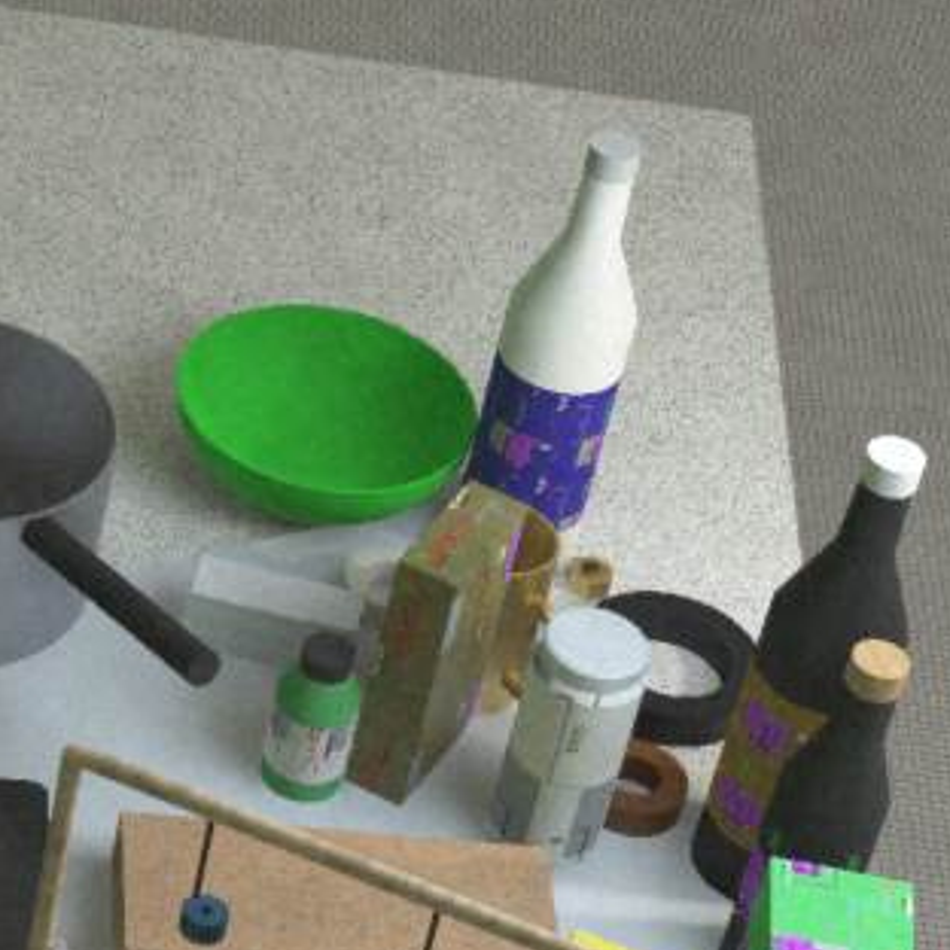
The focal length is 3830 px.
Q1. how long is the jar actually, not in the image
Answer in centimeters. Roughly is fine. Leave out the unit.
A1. 14

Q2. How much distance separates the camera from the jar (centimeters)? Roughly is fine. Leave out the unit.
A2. 209

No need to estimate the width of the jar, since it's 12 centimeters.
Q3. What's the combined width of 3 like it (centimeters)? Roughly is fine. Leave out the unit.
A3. 36

